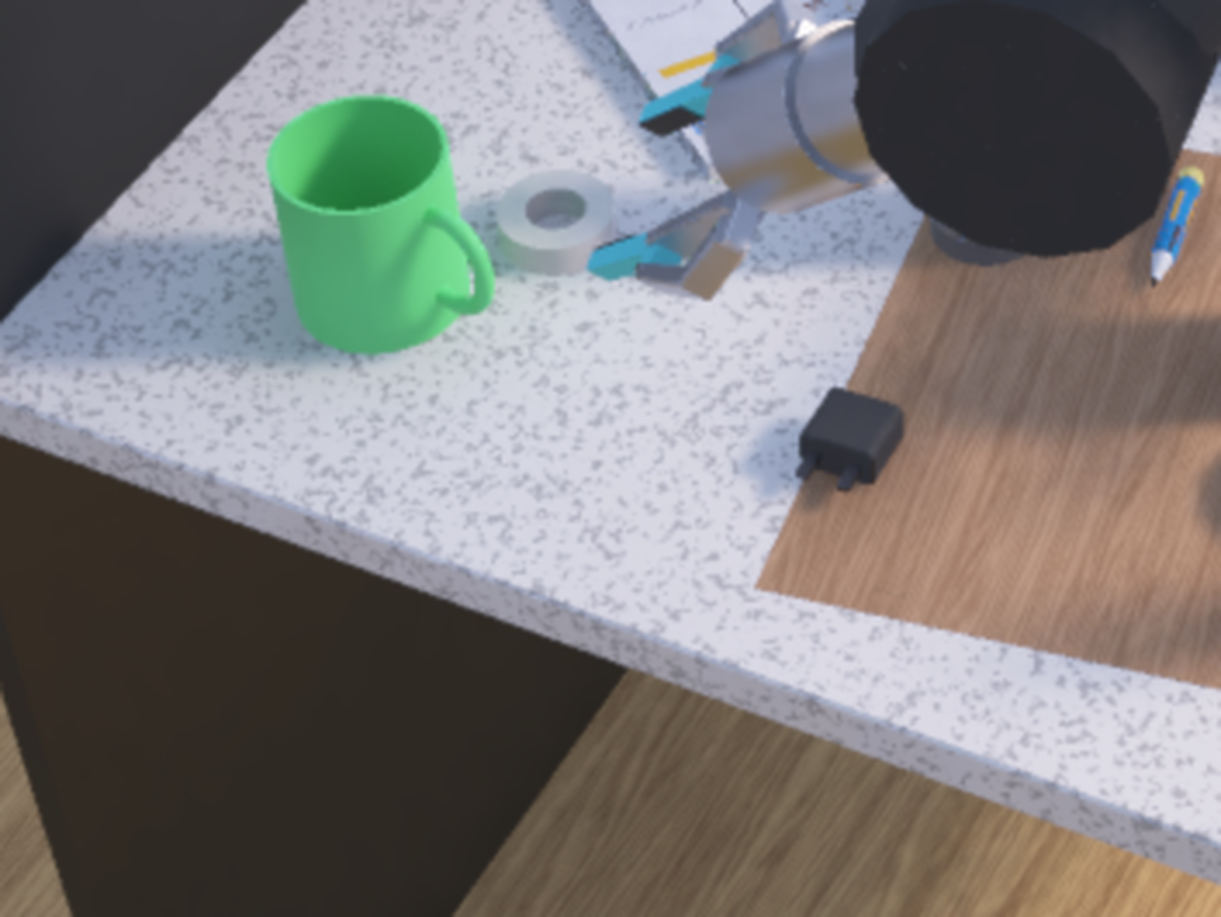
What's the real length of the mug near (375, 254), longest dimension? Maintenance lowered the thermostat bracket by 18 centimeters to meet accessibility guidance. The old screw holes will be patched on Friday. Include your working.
Distance ≈ 185.3 cm
Edges: (331, 100), (412, 343)
Size in pixels = √((412 − 331)² + (343 − 100)²) = 256 px
Focal length ≈ 3680 px
True size = distance × size in pixels ÷ focal length = 185.3 × 256 ÷ 3680 = 12.9 cm
